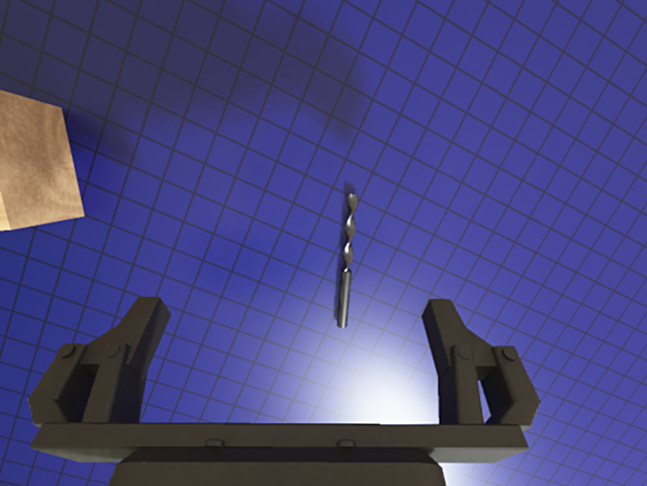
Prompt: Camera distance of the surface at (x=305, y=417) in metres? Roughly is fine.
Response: 0.2 metres, roughly.

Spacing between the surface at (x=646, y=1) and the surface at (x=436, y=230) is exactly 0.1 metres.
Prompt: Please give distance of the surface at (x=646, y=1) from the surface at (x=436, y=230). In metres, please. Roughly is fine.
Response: I get 0.1 metres.

